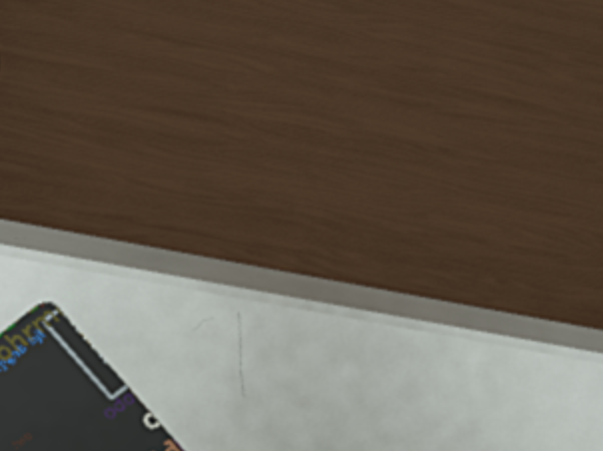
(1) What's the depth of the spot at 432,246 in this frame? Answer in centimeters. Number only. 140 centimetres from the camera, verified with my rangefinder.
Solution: 140
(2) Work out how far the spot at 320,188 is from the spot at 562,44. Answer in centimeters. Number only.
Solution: 41.9
